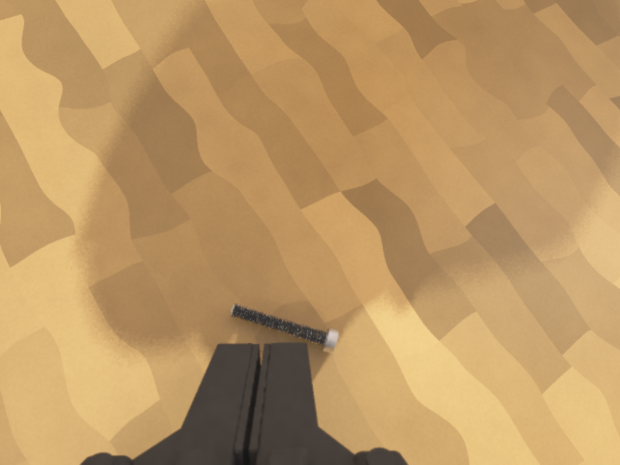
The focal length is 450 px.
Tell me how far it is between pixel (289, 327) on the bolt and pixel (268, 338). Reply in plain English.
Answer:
The vector from pixel (289, 327) on the bolt to pixel (268, 338) has a length of 0.007 meters.
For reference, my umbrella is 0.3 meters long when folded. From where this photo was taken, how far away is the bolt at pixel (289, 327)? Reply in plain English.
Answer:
The camera is separated from the bolt at pixel (289, 327) by 0.117 meters.
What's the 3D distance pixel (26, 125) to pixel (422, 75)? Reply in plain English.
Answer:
The segment joining pixel (26, 125) and pixel (422, 75) has a length of 0.129 meters.
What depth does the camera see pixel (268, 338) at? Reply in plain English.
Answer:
Along the camera's viewing axis, pixel (268, 338) is 0.12 meters out.
